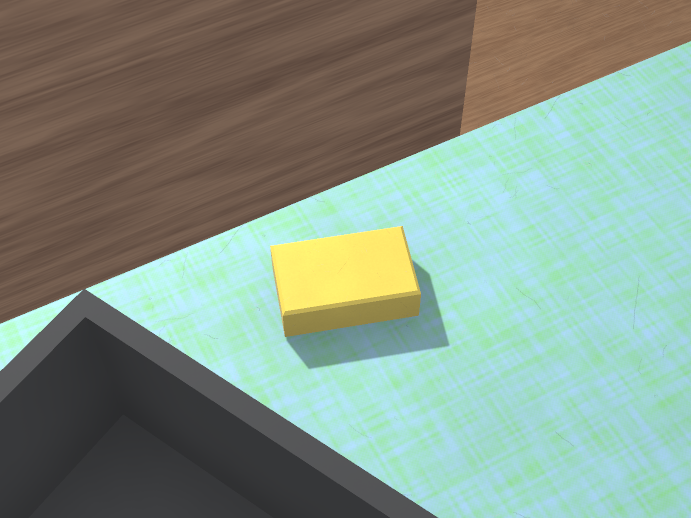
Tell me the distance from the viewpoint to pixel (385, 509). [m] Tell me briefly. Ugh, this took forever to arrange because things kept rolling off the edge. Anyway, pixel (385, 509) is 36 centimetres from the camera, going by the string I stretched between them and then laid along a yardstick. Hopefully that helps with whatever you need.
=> It's 0.36 m.
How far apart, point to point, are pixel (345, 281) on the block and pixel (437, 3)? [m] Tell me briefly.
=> 0.61 m
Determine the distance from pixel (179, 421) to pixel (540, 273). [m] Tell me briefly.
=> 0.197 m
